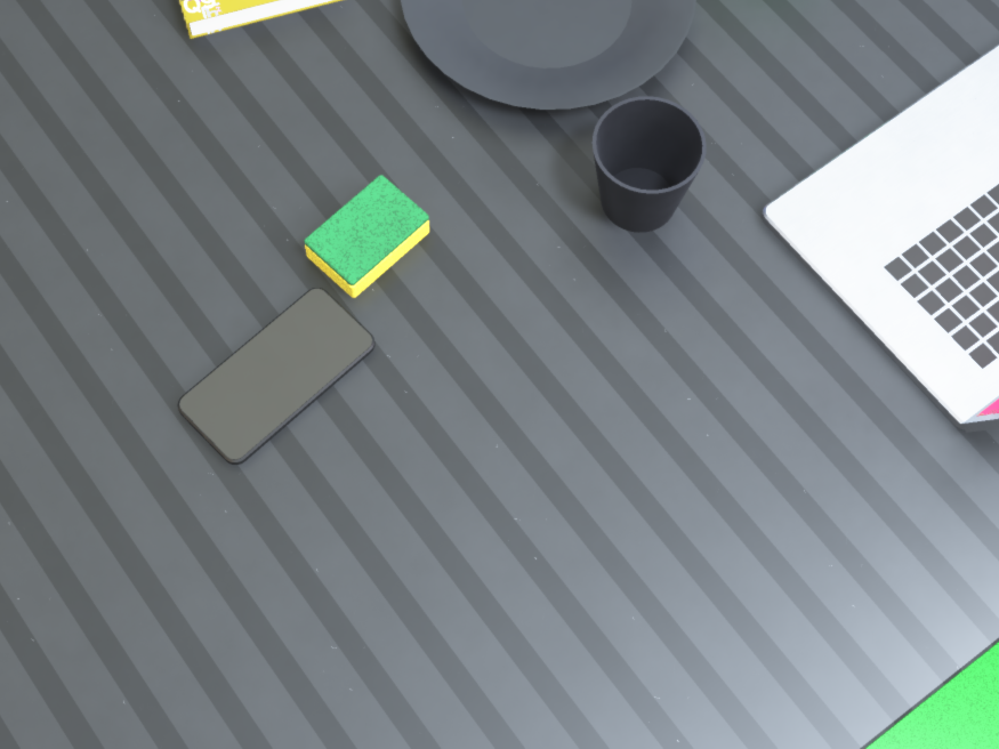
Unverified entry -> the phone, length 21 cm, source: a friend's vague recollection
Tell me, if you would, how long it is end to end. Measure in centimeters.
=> My estimate is 15 cm.
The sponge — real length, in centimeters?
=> around 9 cm
